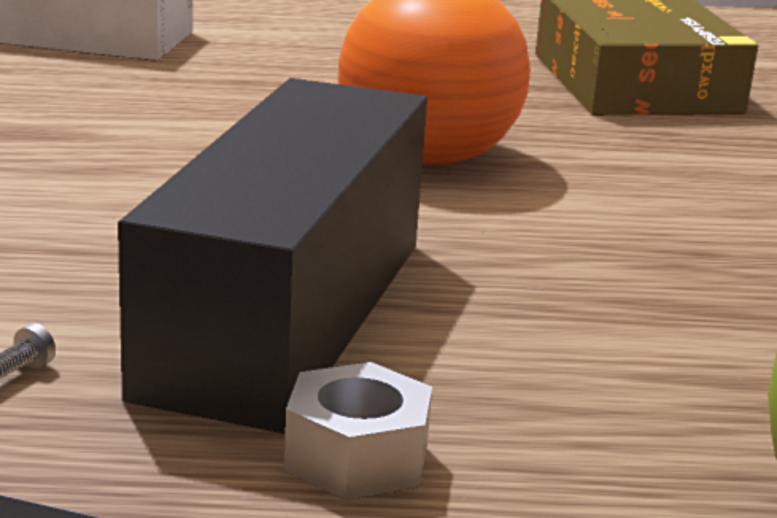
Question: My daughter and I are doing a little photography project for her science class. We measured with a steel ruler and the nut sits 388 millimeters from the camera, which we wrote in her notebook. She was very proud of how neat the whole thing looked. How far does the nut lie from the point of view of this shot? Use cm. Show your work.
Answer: Depth = 38.8 cm (your figure)
No estimate is needed, so the answer is 38.8 cm.
